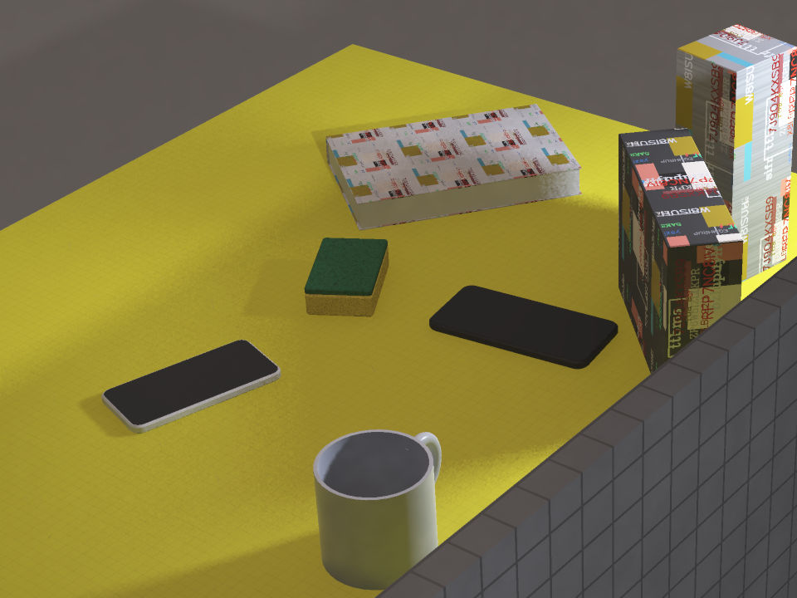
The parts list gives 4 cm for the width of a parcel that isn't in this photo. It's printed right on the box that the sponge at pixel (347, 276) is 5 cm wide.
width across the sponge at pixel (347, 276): 5 cm
